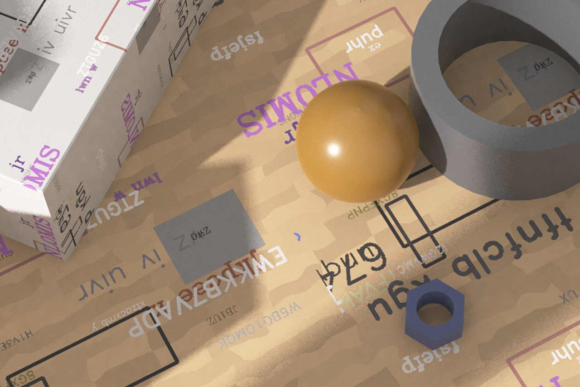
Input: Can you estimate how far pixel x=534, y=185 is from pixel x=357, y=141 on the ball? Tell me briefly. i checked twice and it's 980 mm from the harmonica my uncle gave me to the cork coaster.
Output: From pixel x=357, y=141 on the ball to pixel x=534, y=185 it is 90 mm.
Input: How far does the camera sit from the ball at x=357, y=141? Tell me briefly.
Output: The camera sees the ball at x=357, y=141 at a depth of 749 mm.
